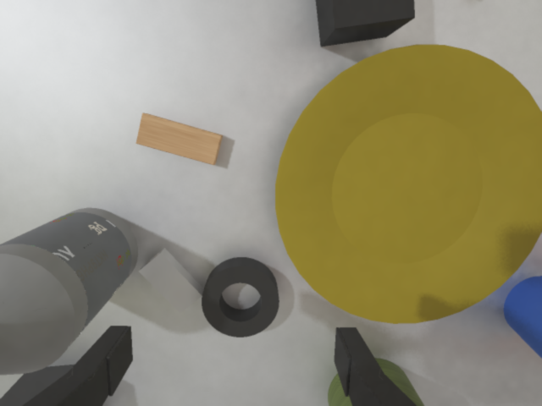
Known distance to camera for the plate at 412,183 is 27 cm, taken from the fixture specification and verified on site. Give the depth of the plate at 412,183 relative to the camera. 27 cm
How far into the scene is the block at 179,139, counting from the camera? 24.8 cm
